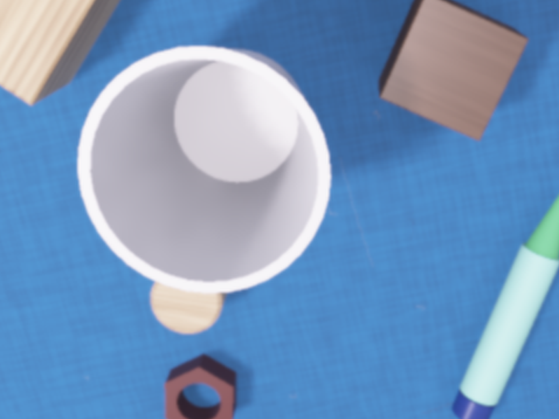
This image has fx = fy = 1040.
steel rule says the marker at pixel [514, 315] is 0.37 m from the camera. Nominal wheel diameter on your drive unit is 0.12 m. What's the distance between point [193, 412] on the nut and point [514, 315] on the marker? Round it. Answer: In the real scene, point [193, 412] on the nut and point [514, 315] on the marker are separated by 0.13 m, point to point.
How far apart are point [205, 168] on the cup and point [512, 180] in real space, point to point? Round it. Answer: As the crow flies, point [205, 168] on the cup to point [512, 180] is 0.11 m.
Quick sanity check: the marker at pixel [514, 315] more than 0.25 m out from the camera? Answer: Yes
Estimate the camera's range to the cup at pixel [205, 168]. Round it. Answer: The z-distance from the camera to the cup at pixel [205, 168] is 0.38 m.
